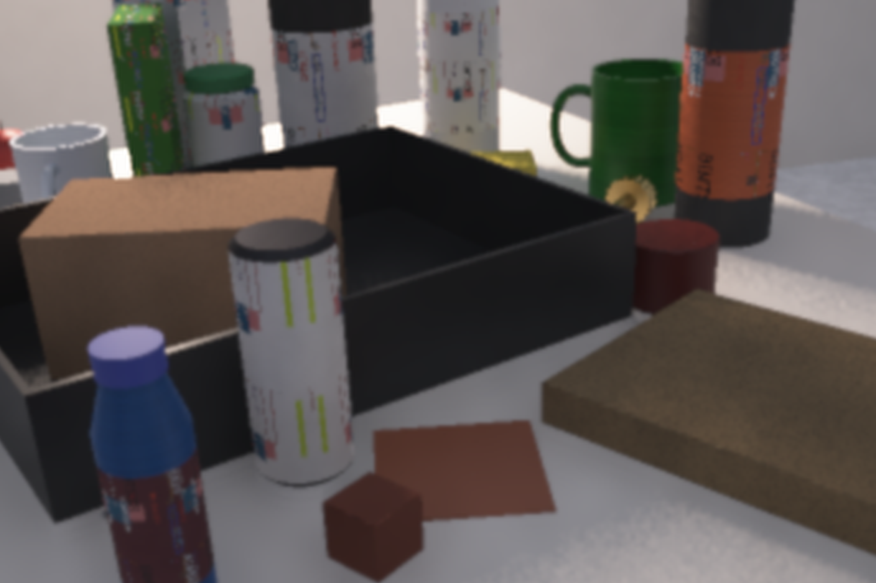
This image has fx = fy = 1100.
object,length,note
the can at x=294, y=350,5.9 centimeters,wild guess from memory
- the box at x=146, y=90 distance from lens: 89.5 centimeters
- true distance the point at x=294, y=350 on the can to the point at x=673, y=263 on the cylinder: 30.4 centimeters
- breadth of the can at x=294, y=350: 5.1 centimeters
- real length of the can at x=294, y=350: 13.8 centimeters
